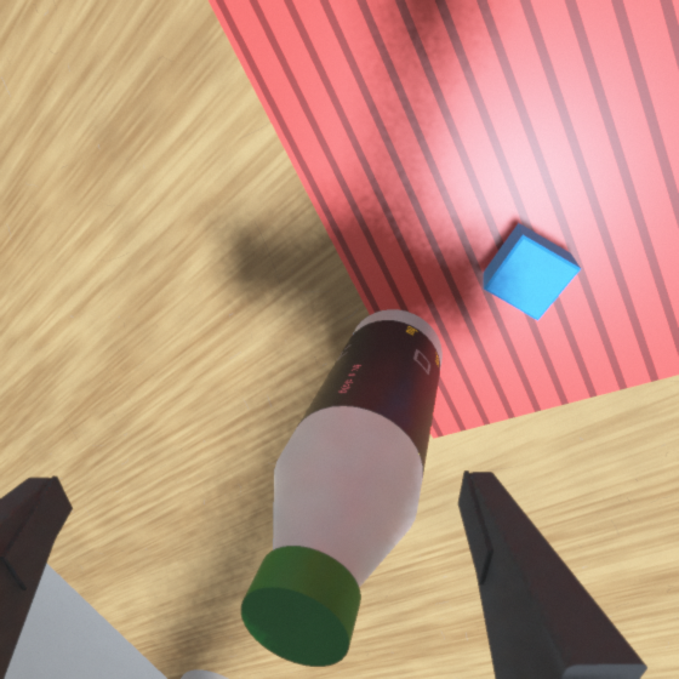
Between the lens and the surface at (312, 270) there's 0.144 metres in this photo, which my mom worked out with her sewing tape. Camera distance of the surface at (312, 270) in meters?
0.144 metres.
